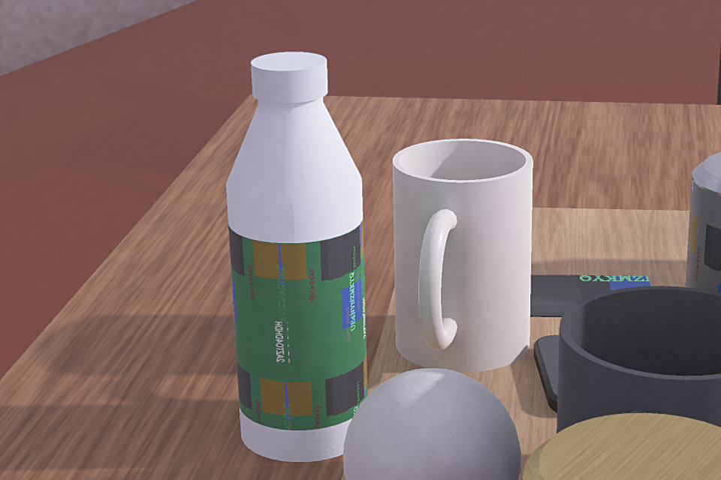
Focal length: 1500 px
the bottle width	5cm
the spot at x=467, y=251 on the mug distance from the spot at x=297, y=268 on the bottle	11cm
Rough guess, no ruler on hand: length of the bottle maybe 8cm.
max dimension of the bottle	17cm
